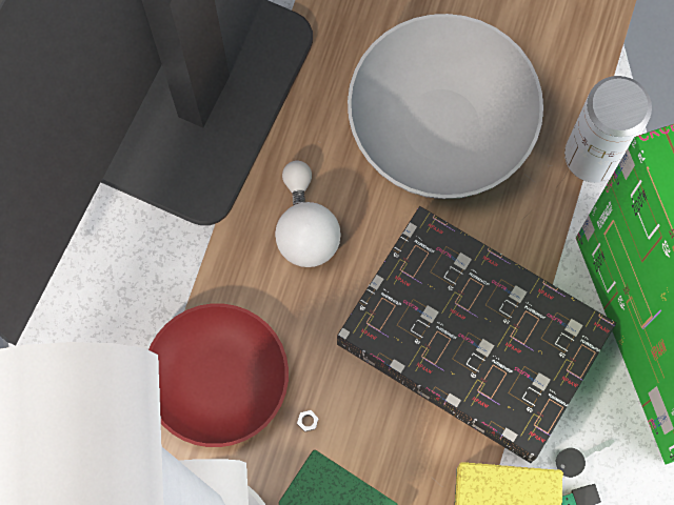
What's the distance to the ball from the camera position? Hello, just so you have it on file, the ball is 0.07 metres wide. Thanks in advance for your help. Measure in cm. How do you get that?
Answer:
Real size = 7.0 cm (your figure)
Edges: (285, 212), (330, 257)
Size in pixels = √((330 − 285)² + (257 − 212)²) = 64 px
Focal length ≈ 1480 px
Distance = focal length × real size ÷ size in pixels = 1480 × 7.0 ÷ 64 = 161.9 cm
